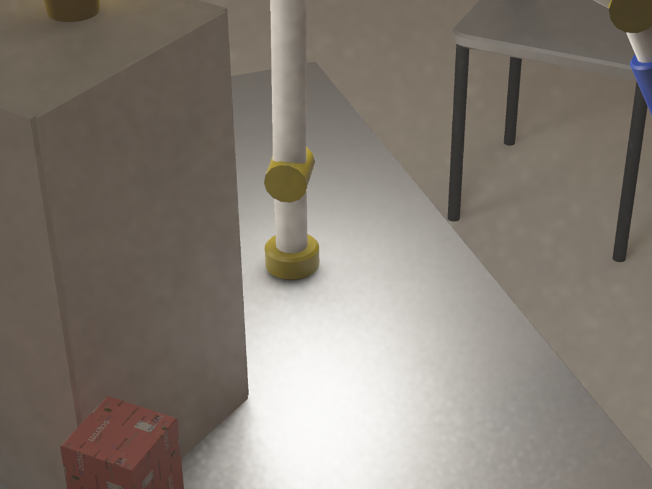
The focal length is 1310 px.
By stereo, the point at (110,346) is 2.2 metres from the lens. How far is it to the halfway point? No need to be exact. 1.1 metres
